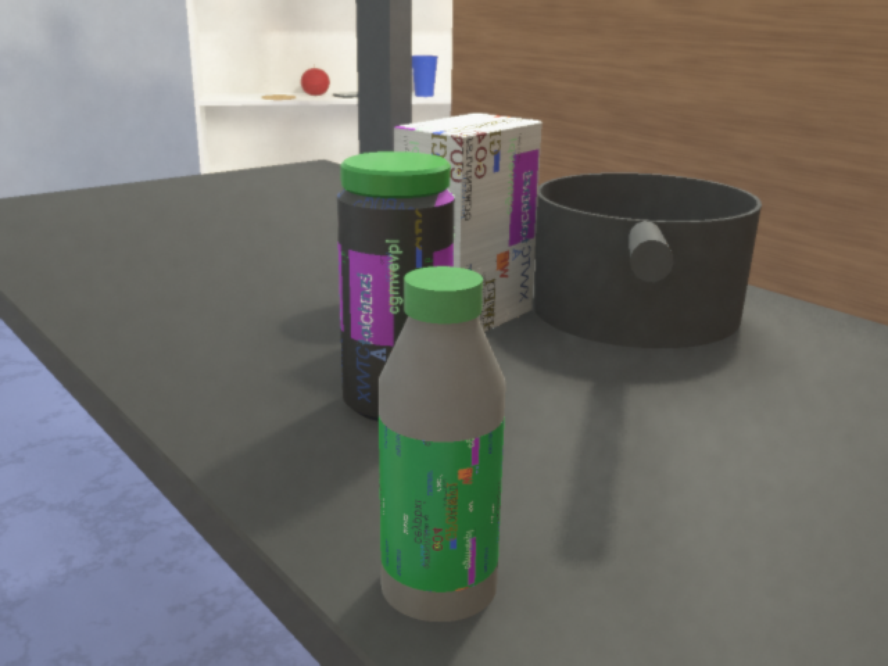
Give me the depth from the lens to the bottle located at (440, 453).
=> roughly 34.4 cm
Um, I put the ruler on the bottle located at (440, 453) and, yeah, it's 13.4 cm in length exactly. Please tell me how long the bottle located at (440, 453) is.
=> 13.4 cm
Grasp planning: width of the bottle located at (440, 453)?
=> roughly 4.5 cm
